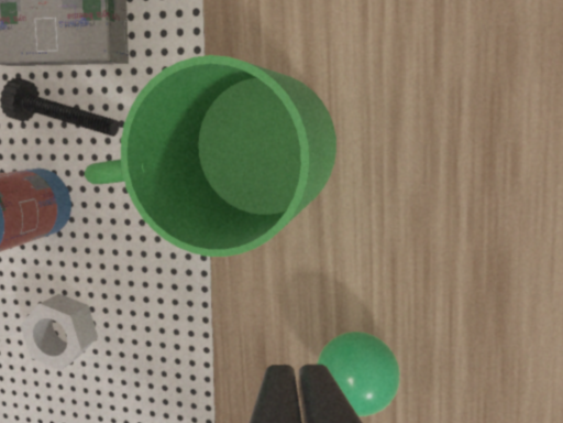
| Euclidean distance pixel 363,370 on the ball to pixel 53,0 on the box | 248 mm |
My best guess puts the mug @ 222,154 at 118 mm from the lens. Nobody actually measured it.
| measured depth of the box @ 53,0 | 284 mm |
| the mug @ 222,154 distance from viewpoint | 298 mm |
